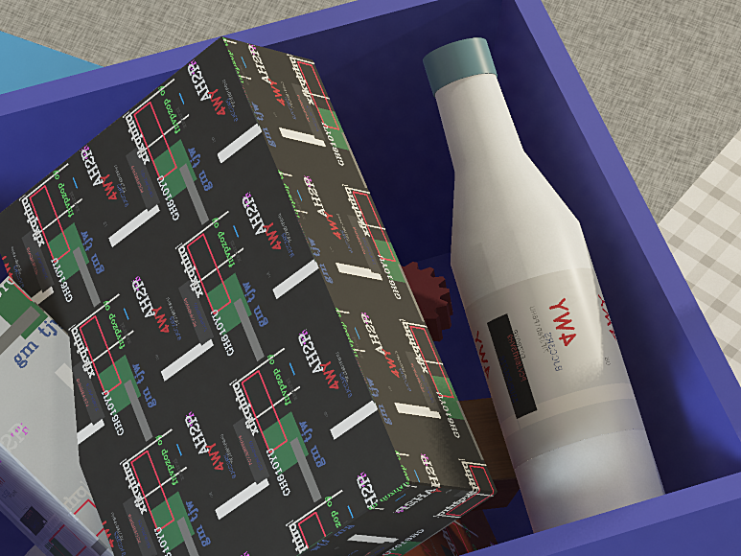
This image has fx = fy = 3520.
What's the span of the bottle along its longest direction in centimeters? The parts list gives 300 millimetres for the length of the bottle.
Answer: 30
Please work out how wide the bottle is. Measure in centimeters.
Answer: 8
